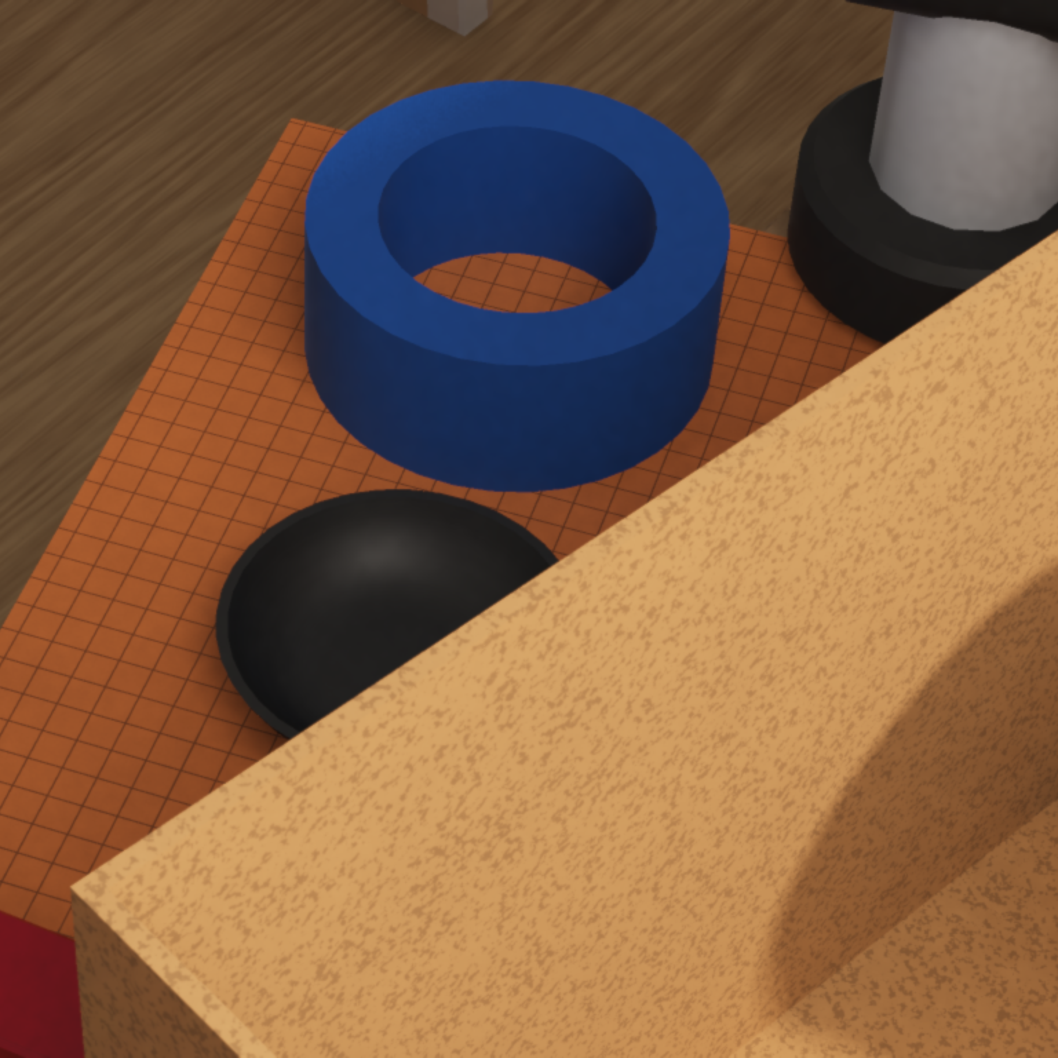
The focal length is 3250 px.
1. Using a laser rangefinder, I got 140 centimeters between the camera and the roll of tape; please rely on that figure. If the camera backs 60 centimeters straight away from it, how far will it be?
200 centimeters
